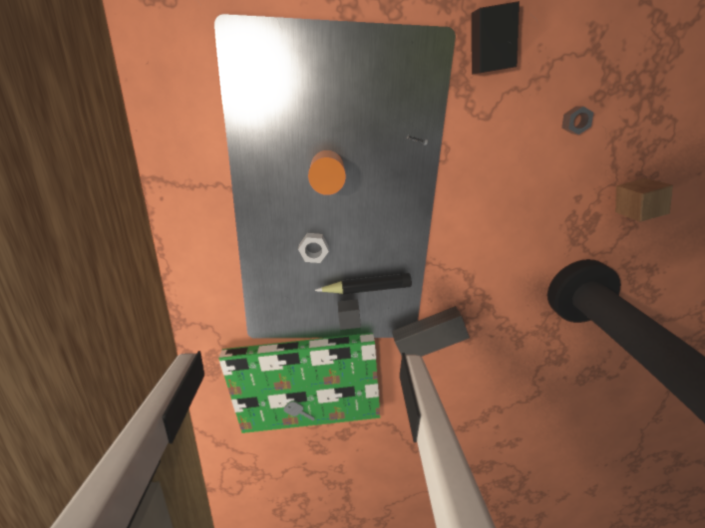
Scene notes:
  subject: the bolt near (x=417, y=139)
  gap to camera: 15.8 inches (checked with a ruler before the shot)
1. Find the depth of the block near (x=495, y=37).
Roughly 13.7 inches.
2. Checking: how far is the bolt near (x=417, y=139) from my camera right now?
15.8 inches.
